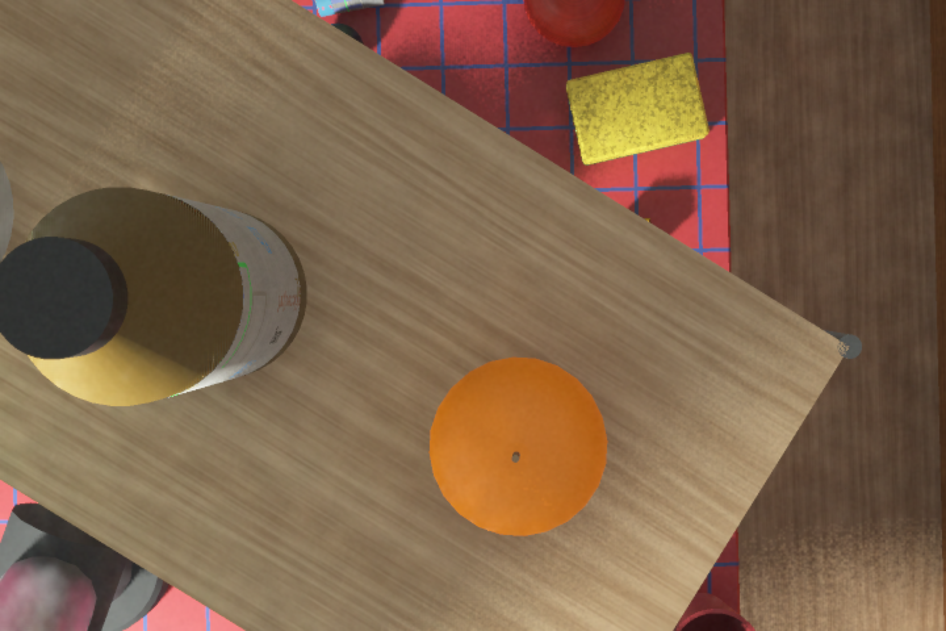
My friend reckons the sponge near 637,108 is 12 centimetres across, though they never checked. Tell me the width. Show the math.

Depth ≈ 111.7 cm
Edges: (628, 67), (647, 151)
Size in pixels = √((647 − 628)² + (151 − 67)²) = 86 px
Focal length ≈ 1500 px
True size = depth × size in pixels / focal length = 111.7 × 86 / 1500 = 6.4 cm
